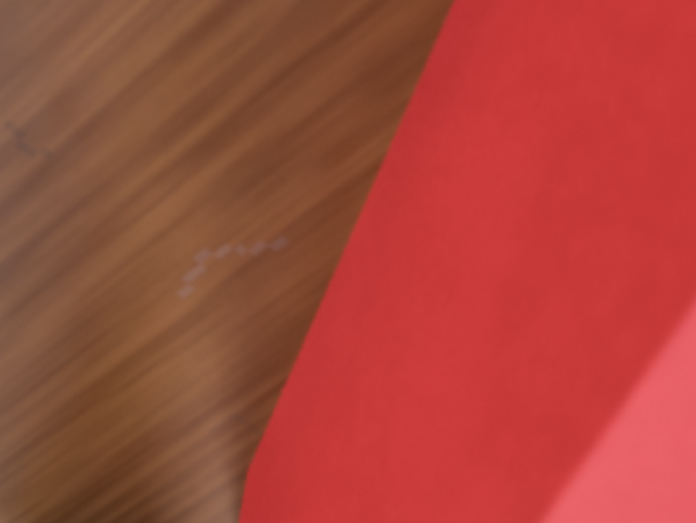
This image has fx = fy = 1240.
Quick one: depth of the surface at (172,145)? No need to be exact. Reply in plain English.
Measured from the camera, the surface at (172,145) is 8 cm away.
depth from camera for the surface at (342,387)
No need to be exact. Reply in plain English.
Relative to the camera, the surface at (342,387) sits at a depth of 7 cm.
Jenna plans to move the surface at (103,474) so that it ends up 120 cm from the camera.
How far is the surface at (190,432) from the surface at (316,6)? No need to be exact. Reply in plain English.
The distance from the surface at (190,432) to the surface at (316,6) is 4 cm.
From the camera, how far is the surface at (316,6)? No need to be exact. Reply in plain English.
The surface at (316,6) sits 8 cm from the camera.
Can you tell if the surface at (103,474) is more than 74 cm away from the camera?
No
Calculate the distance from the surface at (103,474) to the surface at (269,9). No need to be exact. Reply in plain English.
As the crow flies, the surface at (103,474) to the surface at (269,9) is 5 cm.
